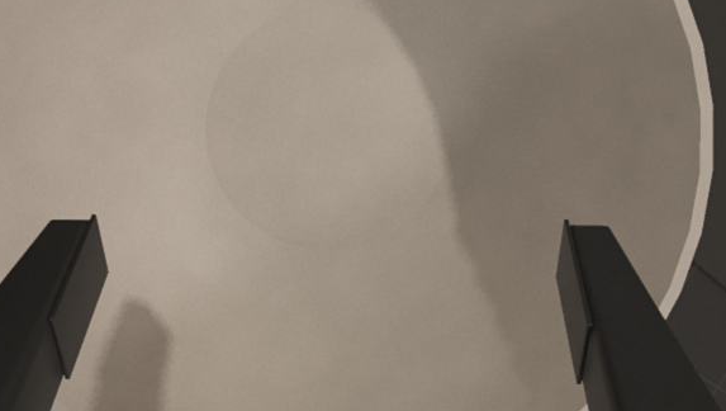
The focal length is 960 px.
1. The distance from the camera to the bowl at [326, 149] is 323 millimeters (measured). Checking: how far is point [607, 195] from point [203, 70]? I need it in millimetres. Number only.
135
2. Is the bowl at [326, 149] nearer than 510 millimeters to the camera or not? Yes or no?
Yes
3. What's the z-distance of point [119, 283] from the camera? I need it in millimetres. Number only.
300
